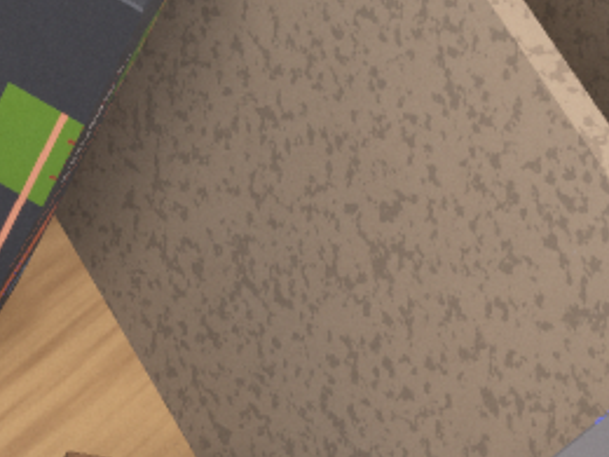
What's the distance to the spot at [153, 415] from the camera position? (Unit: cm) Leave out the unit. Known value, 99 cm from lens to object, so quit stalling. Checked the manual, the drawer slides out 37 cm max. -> 99
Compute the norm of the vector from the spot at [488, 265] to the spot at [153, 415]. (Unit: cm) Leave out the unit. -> 17.5
